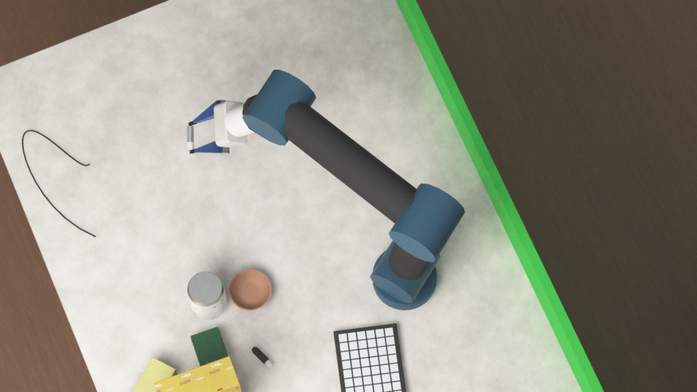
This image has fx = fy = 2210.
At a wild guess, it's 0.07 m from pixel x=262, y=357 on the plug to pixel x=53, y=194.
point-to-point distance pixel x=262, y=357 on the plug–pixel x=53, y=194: 0.57 m
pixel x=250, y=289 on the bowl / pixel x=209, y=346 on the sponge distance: 0.15 m
